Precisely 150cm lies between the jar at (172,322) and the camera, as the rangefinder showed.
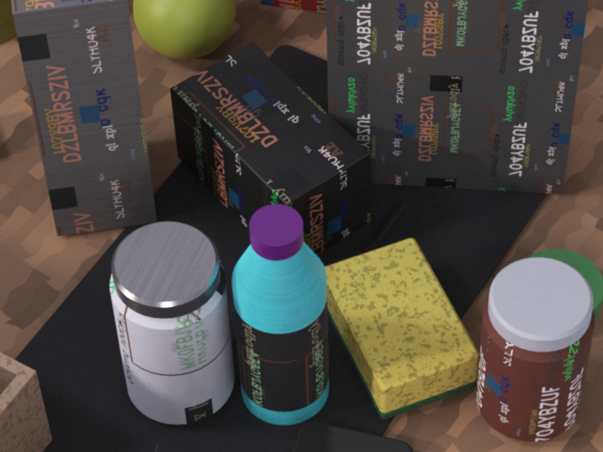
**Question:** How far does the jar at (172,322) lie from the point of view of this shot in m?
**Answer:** 1.5 m from the camera.

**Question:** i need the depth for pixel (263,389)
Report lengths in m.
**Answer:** 1.579 m.

